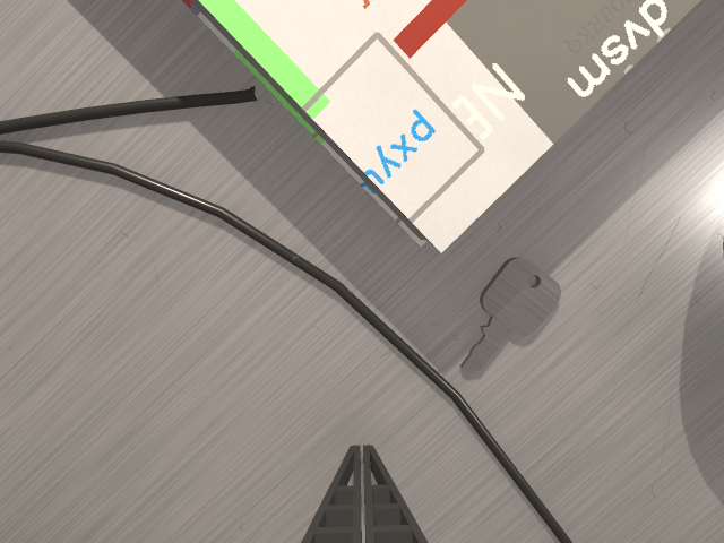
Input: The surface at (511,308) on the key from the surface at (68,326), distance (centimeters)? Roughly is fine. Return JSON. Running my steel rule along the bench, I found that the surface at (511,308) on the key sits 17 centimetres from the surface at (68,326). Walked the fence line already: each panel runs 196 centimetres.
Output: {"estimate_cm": 17}
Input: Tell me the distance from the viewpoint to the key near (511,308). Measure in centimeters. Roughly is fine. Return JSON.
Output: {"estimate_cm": 15}
